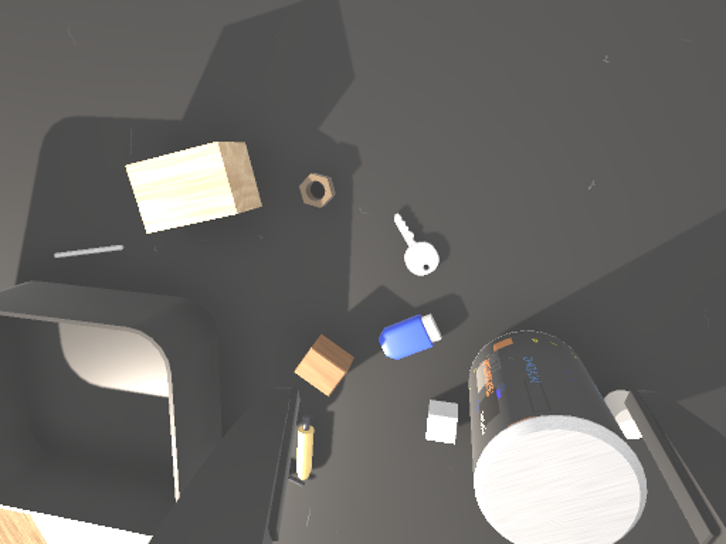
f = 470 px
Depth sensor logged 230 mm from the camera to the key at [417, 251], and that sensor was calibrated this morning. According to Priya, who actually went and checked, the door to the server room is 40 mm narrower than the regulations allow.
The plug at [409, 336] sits 236 mm from the camera.
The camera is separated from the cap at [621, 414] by 216 mm.
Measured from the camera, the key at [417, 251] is 230 mm away.
